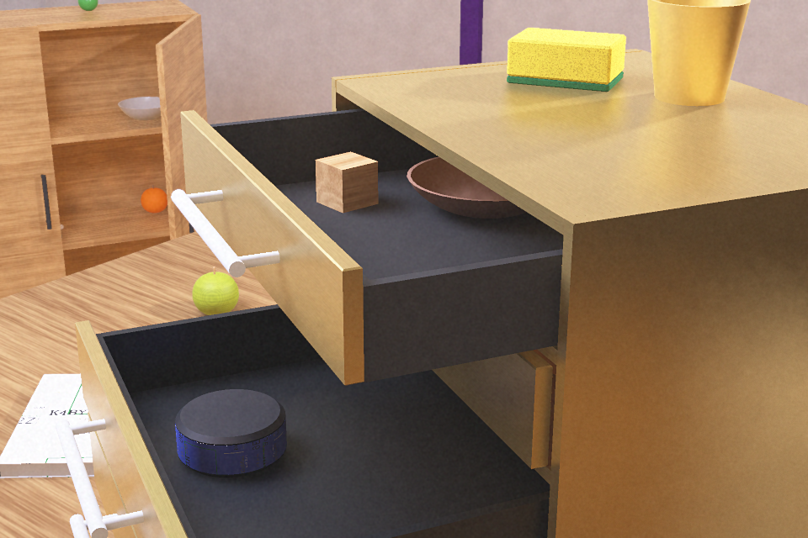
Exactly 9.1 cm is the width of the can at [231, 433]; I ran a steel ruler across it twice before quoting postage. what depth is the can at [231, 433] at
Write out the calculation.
True size ~ 9.1 cm (given)
Opposite edges: (176, 435), (285, 431)
Apparent size = sqrt((285 - 176)**2 + (435 - 431)**2) = 109 px
Focal length ~ 1210 px
Depth = focal length * true size / apparent size = 1210 * 9.1 / 109 = 101.0 cm
